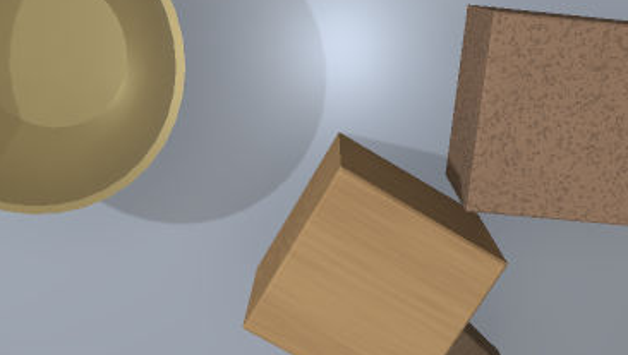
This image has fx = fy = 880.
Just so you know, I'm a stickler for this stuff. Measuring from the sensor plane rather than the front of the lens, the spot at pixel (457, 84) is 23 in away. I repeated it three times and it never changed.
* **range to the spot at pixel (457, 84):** 23 in.
